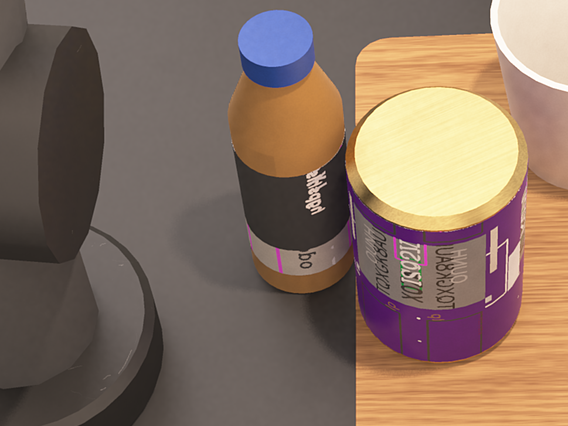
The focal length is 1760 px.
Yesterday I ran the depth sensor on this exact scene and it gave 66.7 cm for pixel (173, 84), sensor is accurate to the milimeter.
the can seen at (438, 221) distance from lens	51.9 cm.
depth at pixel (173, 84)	66.7 cm.
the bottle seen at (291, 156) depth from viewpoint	54.4 cm.
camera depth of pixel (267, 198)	56.4 cm.
